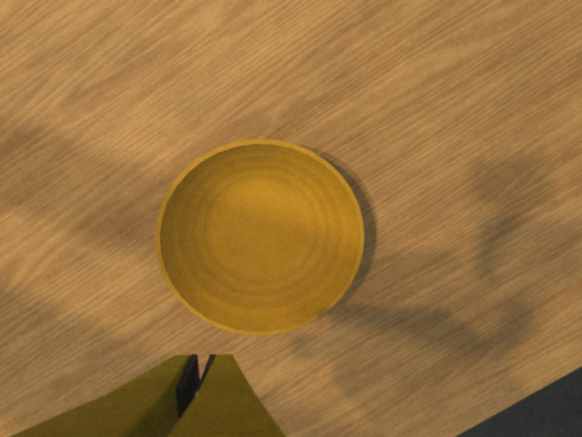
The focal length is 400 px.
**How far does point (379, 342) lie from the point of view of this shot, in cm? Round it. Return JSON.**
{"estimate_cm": 34}

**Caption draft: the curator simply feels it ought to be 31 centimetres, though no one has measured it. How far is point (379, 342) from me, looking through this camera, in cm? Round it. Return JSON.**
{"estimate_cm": 34}

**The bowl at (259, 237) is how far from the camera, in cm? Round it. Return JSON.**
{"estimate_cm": 30}

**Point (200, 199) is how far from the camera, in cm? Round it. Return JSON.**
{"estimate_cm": 28}

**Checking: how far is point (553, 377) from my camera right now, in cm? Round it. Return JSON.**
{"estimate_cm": 37}

